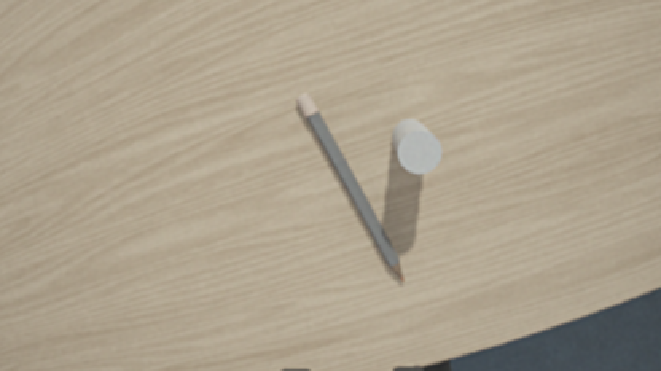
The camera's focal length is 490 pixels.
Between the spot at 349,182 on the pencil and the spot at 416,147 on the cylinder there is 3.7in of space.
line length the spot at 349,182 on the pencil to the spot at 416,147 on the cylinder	3.7in
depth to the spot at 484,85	15.6in
